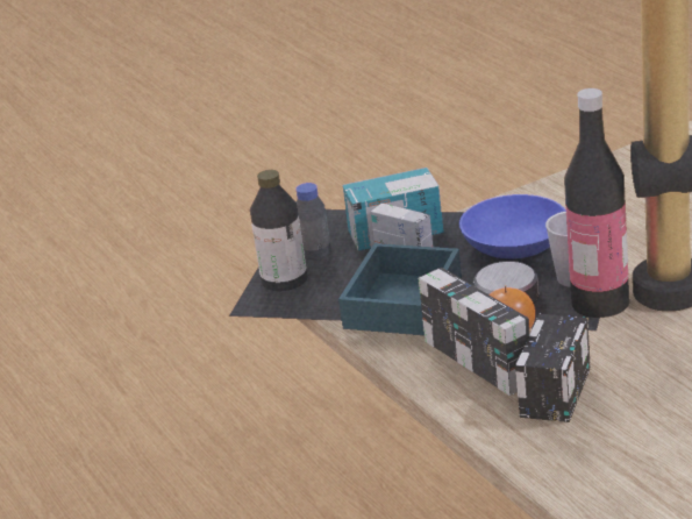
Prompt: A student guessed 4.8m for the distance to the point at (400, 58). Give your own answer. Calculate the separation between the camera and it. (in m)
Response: 4.6m.

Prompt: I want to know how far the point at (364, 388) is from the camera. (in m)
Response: 3.2m.

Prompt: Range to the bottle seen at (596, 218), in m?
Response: 2.1m.

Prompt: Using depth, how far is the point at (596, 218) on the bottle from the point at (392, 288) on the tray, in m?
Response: 0.3m.

